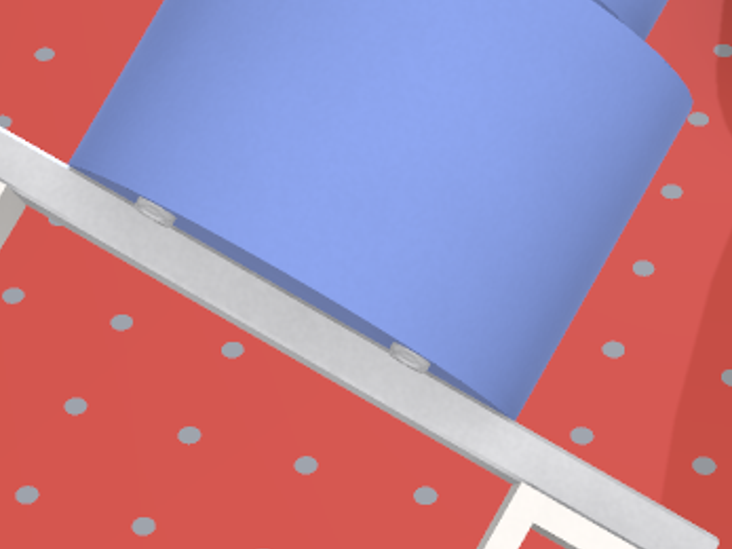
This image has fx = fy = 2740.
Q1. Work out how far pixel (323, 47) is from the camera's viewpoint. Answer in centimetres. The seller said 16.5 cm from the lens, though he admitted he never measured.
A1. 31.1 cm

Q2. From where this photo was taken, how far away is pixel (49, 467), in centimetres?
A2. 59.2 cm

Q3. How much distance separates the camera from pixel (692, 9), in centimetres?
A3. 70 cm

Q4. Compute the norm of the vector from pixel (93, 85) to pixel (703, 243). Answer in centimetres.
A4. 15.7 cm

